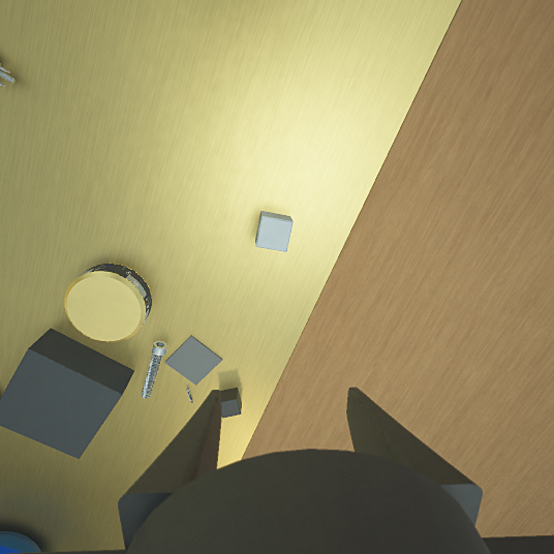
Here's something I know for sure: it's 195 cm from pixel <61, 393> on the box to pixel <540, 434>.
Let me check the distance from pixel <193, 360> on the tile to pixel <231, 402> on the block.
7 cm.
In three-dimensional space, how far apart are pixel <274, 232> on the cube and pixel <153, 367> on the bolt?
22 cm.
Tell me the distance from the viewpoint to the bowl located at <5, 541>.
49 cm.
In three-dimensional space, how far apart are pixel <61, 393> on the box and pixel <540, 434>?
195 cm.
